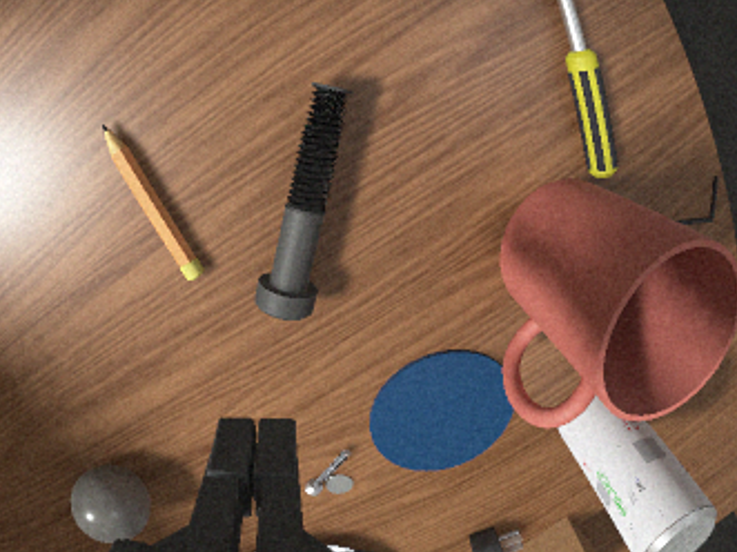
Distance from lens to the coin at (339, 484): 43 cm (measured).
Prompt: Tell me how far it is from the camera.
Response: From what you told me, 43 cm.

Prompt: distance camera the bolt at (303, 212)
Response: It's 29.7 cm away.

